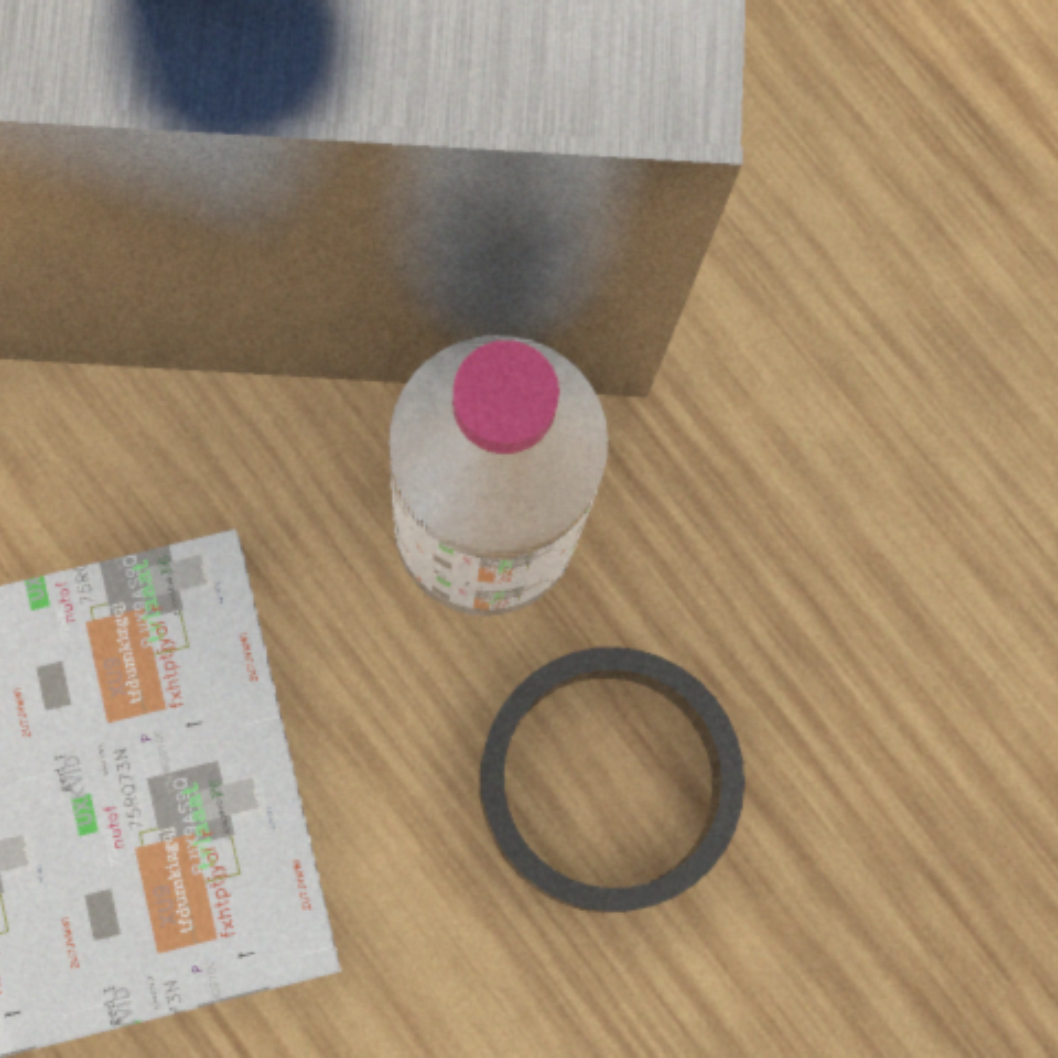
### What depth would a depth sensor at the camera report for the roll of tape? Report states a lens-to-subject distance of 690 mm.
690 mm.

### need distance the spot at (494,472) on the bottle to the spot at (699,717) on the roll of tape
Roughly 159 mm.

